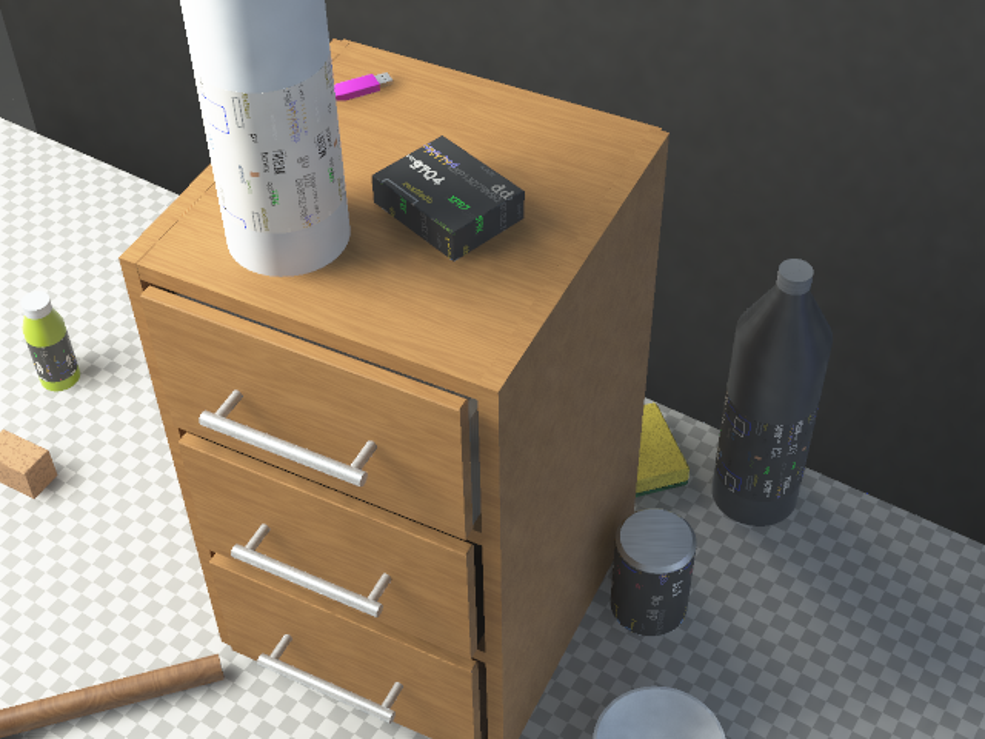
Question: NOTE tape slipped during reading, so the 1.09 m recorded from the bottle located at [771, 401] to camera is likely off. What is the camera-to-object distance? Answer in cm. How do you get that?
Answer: True size ≈ 8.3 cm
Endpoints: (728, 382), (817, 401)
Apparent size = √((817 - 728)² + (401 - 382)²) = 91 px
Focal length ≈ 1460 px
Distance from the camera = focal length · true size / apparent size = 1460 · 8.3 / 91 = 133.2 cm
